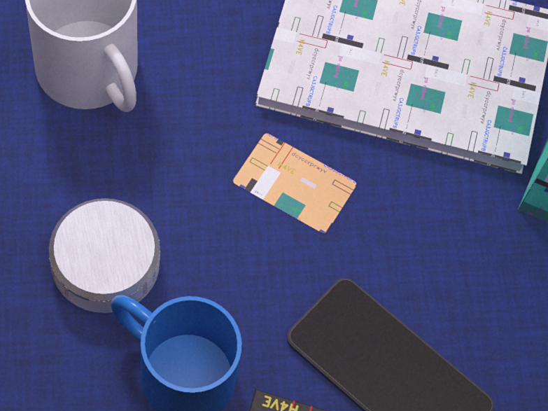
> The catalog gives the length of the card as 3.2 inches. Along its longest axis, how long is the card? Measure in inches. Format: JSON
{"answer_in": 3.2}
